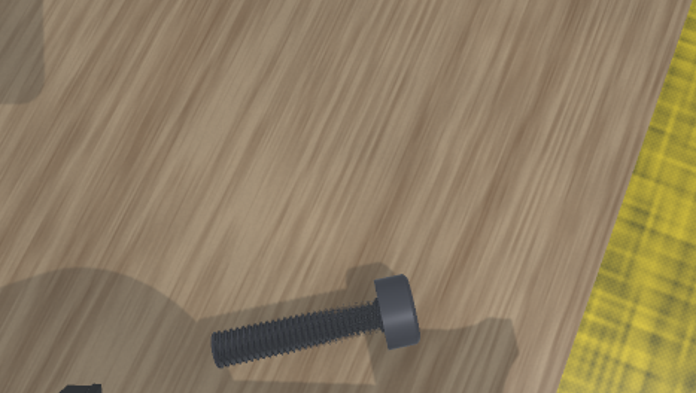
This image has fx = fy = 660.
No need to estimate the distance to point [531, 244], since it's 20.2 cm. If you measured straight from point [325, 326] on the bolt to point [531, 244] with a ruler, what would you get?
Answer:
6.9 cm.
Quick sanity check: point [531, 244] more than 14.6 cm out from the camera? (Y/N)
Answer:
Y.
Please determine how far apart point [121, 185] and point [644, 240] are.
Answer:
16.7 cm.
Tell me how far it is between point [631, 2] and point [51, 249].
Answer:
20.6 cm.
